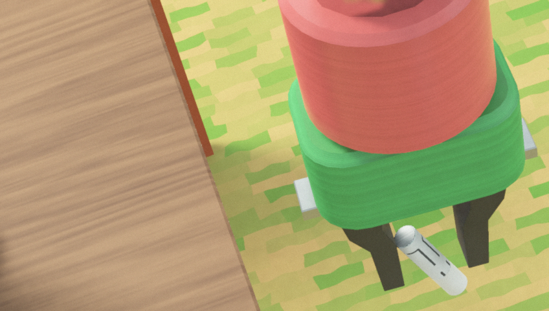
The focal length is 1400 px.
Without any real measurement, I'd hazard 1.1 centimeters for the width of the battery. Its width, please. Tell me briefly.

Around 1 centimeter, I'd say.

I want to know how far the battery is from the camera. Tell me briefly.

It's about 57.4 centimeters away.

